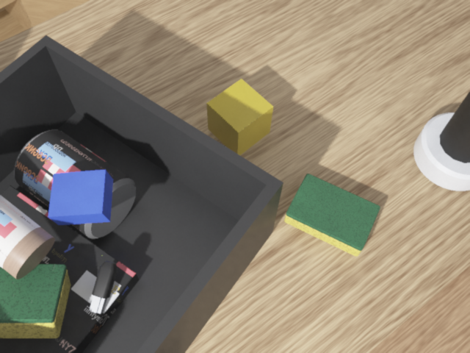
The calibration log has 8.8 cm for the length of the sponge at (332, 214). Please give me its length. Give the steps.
True size ≈ 8.8 cm, as given
There's nothing to calculate: the length is 8.8 cm.
